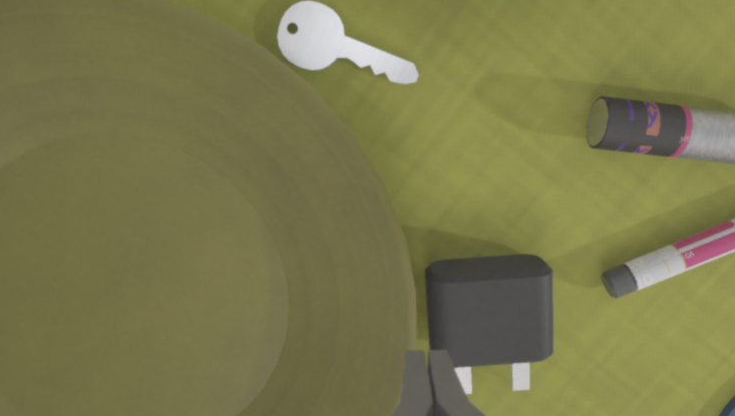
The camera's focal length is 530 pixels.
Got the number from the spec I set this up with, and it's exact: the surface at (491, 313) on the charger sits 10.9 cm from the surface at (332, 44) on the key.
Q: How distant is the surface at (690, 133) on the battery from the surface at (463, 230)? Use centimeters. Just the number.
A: 8.4
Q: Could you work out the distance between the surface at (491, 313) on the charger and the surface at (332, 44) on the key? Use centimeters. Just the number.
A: 10.9
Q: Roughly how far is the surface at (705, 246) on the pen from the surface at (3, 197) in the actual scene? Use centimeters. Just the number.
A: 25.7
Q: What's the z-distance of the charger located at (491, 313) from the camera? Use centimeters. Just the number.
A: 18.5
